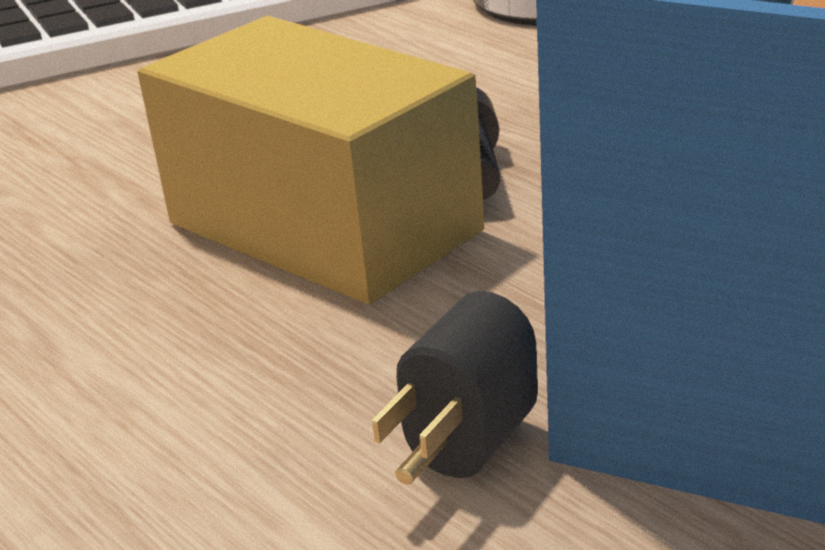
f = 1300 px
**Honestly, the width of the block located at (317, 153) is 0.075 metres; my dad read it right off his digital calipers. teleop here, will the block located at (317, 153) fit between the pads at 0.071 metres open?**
No.

